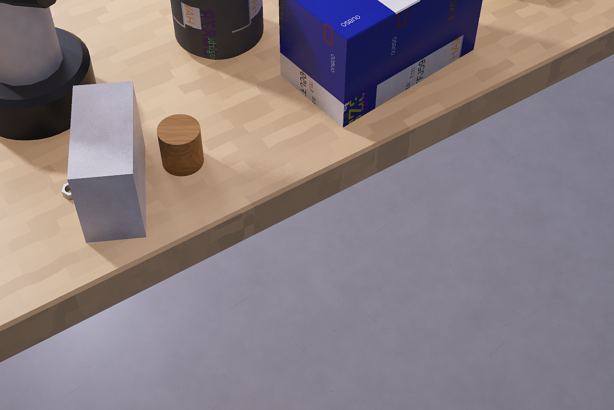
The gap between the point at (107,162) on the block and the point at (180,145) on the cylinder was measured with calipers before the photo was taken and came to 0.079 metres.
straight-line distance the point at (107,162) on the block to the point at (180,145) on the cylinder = 0.079 metres
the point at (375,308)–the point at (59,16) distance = 1.201 metres
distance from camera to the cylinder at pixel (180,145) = 0.733 metres
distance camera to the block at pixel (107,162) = 0.67 metres
